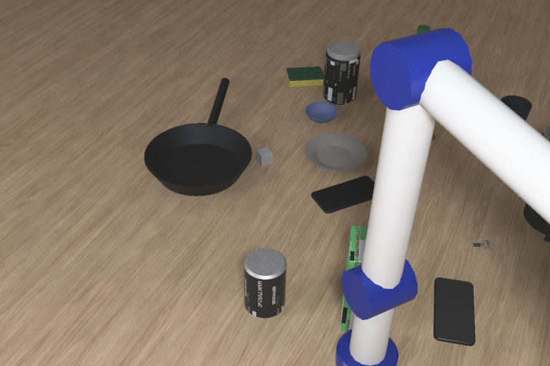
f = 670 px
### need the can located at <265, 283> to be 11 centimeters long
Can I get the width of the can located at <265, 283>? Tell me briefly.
Approximately 7 centimeters.

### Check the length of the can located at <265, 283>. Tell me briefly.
Somewhere around 12 centimeters.

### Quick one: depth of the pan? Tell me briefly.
155 centimeters, roughly.

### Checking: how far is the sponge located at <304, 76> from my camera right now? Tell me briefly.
Maybe 180 centimeters.

